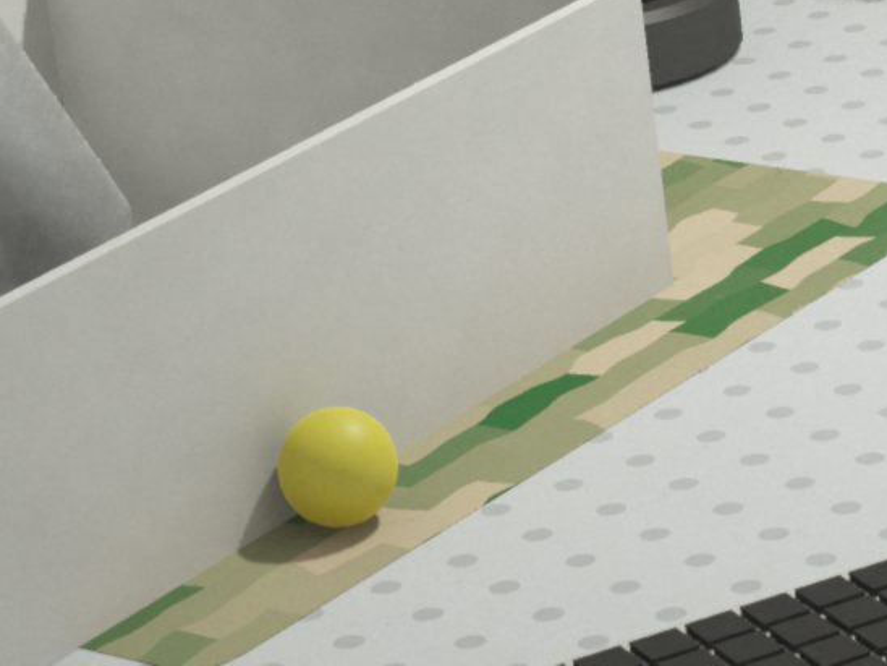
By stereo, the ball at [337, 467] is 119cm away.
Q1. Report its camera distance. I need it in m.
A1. 1.19

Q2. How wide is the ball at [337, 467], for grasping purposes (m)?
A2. 0.03

